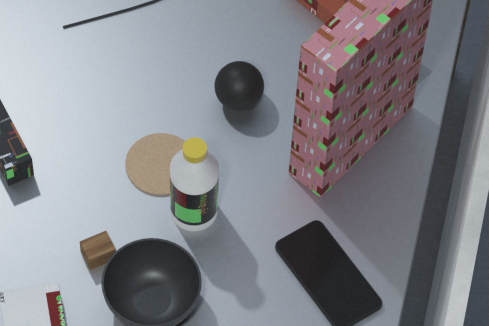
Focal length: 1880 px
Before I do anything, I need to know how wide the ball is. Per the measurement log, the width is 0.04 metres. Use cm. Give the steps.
True span: about 4.0 cm (given)
No estimate is needed, so the answer is 4.0 cm.
